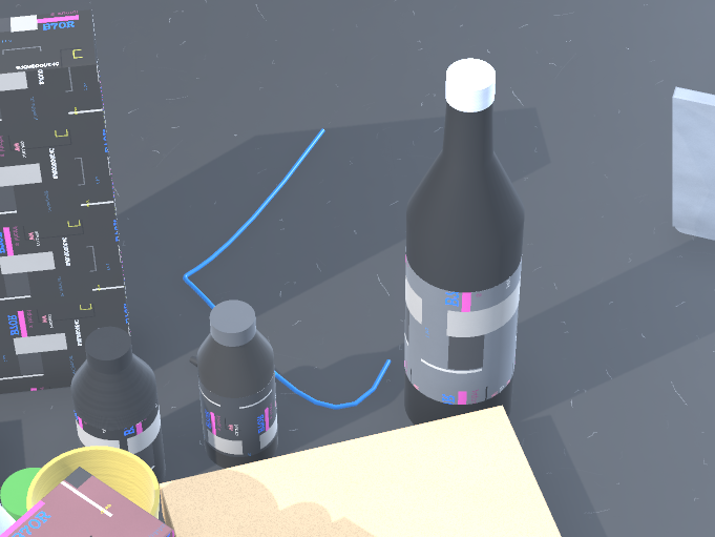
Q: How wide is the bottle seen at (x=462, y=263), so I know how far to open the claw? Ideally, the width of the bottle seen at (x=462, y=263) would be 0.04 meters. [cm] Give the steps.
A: Depth ≈ 146.8 cm
Endpoints: (407, 241), (522, 243)
Span in the image = √((522 - 407)² + (243 - 241)²) = 115 px
Focal length ≈ 2280 px
Actual span = depth · span in the image / focal length = 146.8 · 115 / 2280 = 7.4 cm
